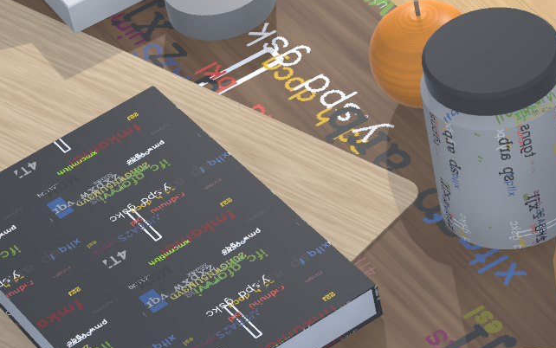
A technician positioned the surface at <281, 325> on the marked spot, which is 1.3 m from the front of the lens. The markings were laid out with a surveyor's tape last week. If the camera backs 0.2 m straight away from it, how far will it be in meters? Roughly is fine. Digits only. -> 1.5
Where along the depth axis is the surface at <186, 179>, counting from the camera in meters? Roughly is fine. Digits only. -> 1.4
